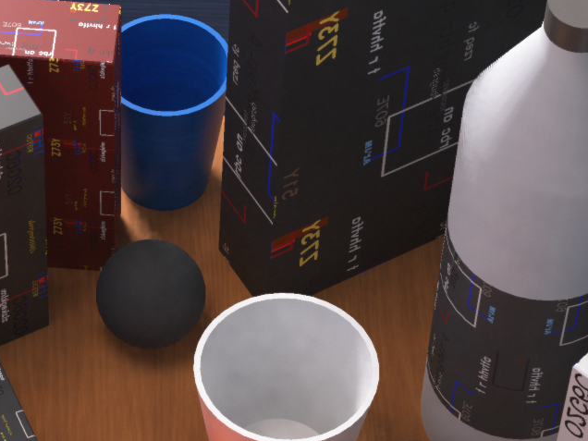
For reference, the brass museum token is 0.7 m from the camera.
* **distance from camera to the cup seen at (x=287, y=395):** 1.46 m.
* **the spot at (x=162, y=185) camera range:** 1.54 m.
